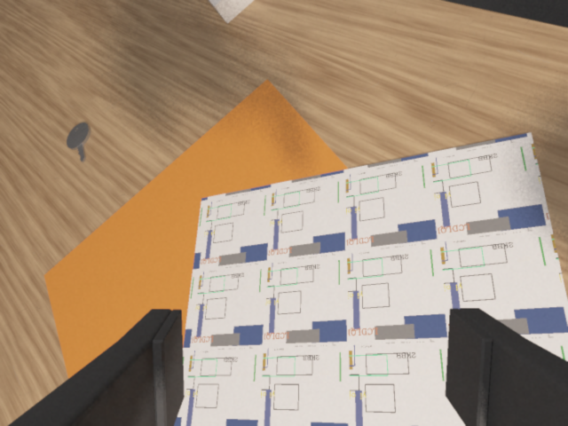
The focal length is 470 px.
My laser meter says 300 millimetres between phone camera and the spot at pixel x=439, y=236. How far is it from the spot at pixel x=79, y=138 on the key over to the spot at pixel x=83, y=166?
40 millimetres
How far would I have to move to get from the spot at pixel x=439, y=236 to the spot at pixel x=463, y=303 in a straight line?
45 millimetres
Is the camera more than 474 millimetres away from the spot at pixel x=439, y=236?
no
